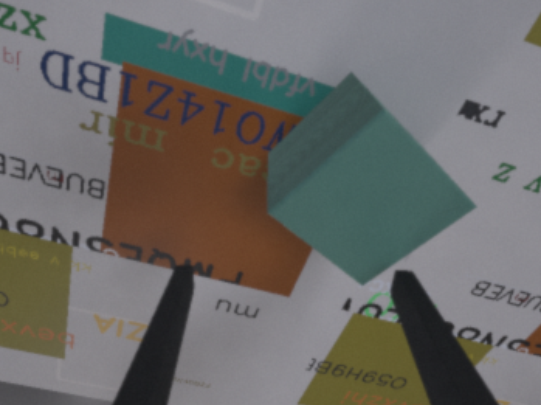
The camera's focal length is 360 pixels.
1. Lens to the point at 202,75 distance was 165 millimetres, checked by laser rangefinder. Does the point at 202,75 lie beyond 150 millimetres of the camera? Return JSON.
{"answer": true}
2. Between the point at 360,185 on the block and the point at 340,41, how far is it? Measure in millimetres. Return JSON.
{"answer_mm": 70}
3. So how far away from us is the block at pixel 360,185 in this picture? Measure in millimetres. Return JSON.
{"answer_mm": 132}
